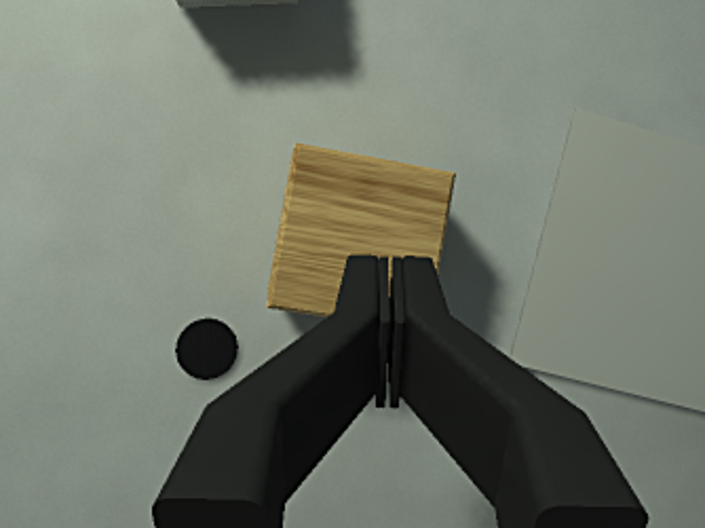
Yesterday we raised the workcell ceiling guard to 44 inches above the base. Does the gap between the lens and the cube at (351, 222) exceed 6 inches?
yep
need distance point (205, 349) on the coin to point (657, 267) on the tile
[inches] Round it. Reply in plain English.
That's roughly 6 inches.
